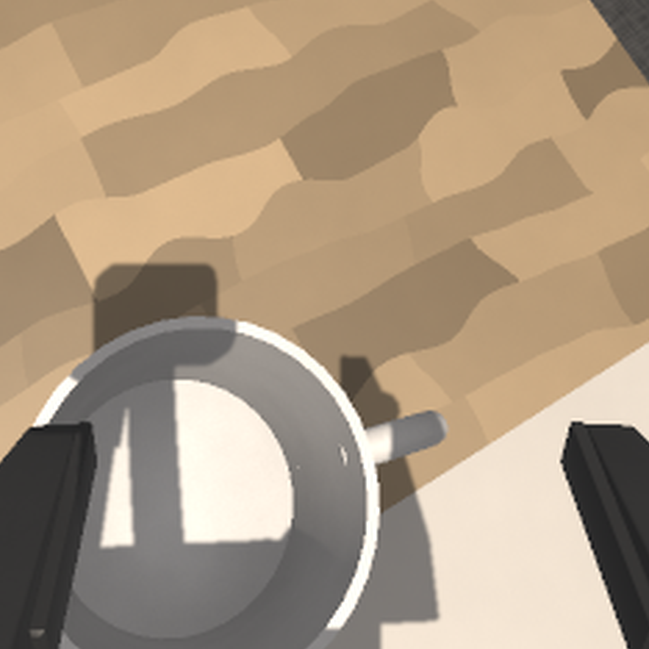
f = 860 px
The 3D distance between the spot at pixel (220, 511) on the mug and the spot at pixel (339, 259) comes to 10.4 cm.
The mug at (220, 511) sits 31.2 cm from the camera.
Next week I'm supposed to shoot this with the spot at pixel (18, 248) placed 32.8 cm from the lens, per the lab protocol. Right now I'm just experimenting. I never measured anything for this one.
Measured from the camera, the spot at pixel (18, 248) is 31.6 cm away.
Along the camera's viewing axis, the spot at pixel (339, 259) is 34.5 cm out.
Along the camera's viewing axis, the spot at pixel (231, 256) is 33.5 cm out.
